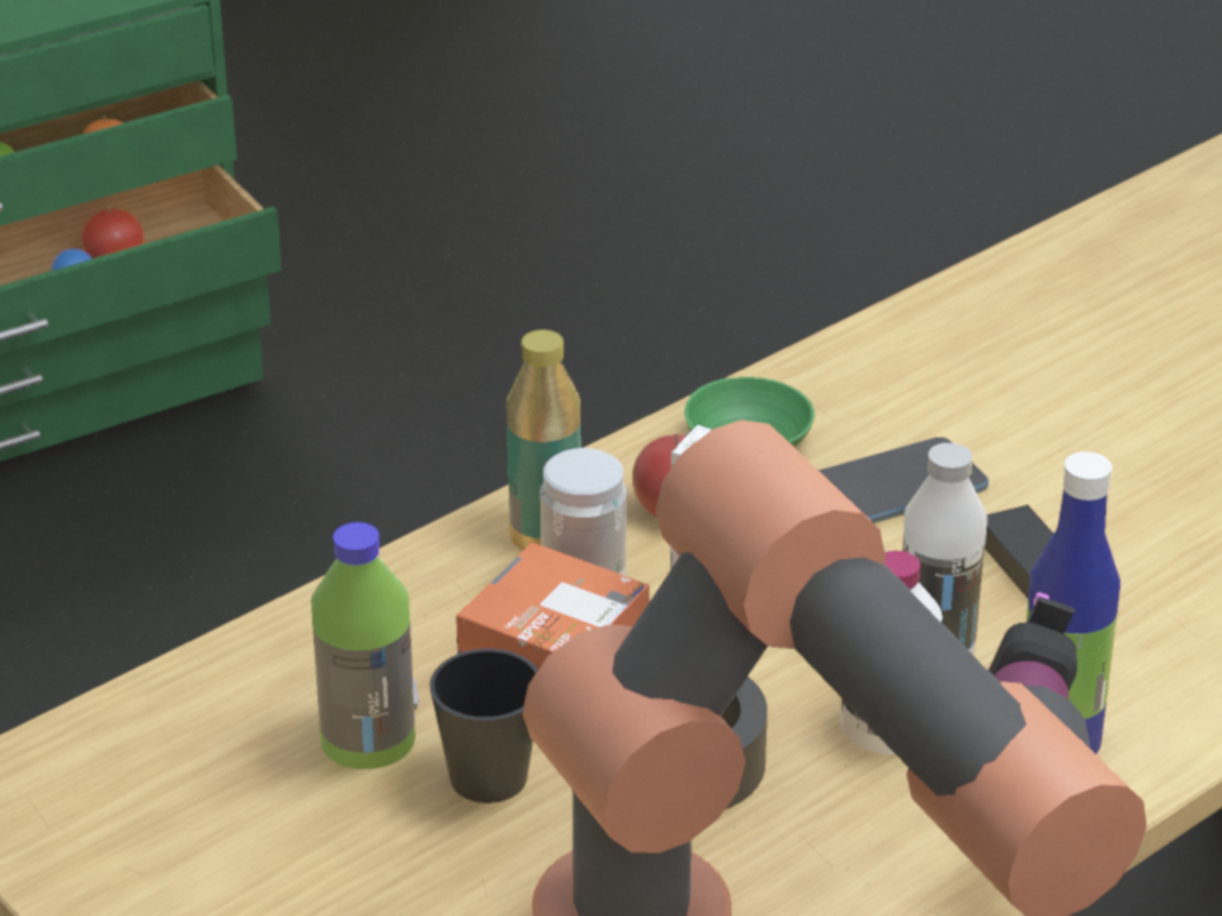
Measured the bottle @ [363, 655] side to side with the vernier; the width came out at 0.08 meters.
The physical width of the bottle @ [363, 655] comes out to 0.08 meters.
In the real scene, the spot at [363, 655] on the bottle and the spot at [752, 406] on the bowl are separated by 0.64 meters, point to point.
